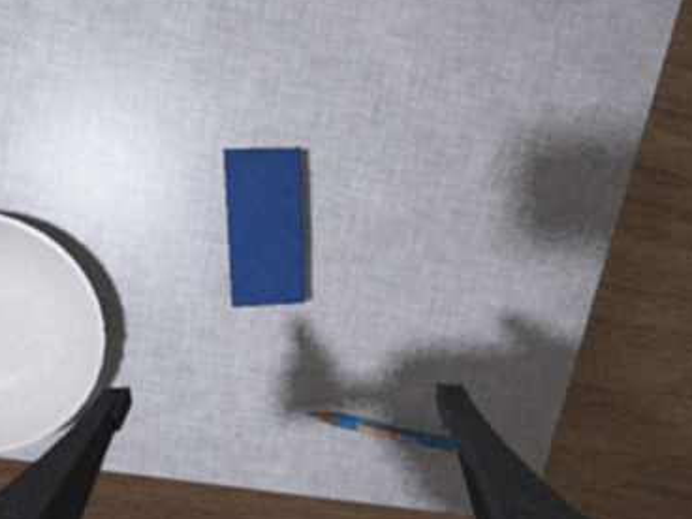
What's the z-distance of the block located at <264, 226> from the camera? ~380 mm
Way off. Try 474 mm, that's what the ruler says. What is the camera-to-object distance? 474 mm
